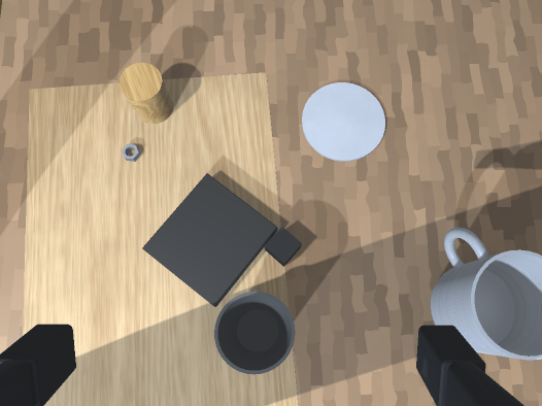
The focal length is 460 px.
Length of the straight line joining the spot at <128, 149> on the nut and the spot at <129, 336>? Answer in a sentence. The distance from the spot at <128, 149> on the nut to the spot at <129, 336> is 19.8 cm.
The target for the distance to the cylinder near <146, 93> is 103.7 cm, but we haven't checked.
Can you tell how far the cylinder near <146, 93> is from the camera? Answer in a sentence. The camera is separated from the cylinder near <146, 93> by 47.1 cm.
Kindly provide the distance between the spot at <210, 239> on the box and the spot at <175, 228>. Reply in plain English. Straight-line distance, the spot at <210, 239> on the box to the spot at <175, 228>: 3.8 cm.
